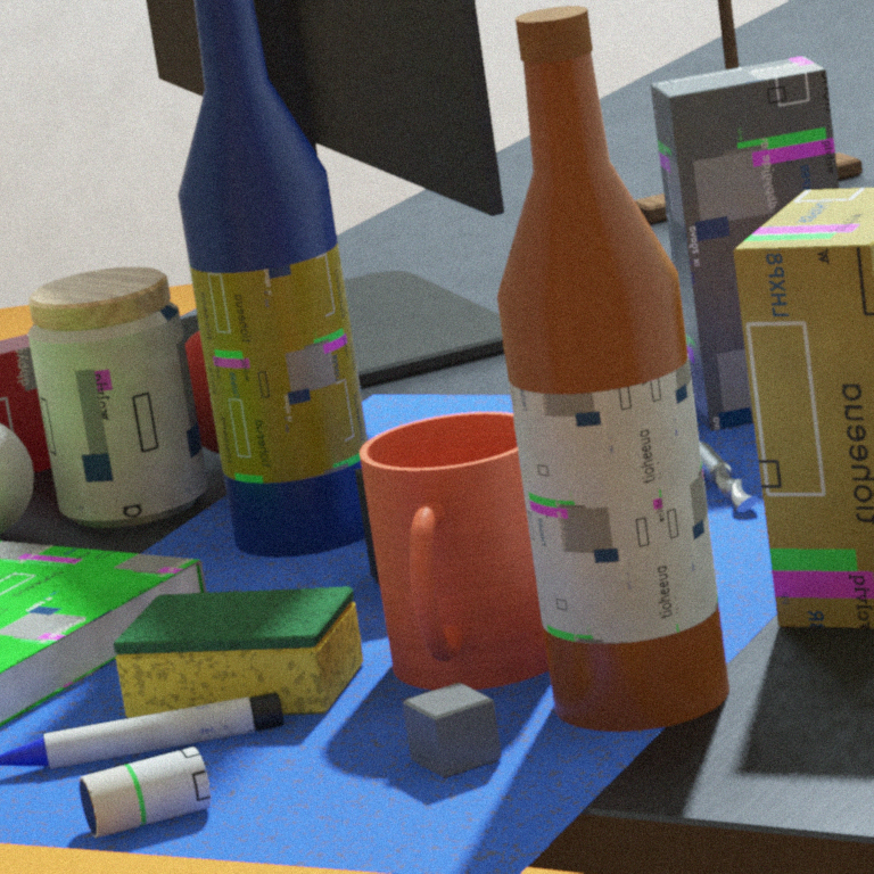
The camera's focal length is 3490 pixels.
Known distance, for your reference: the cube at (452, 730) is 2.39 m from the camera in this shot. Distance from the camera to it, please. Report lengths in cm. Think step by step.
Depth = 239.0 cm (as stated)
Answer: 239.0 cm
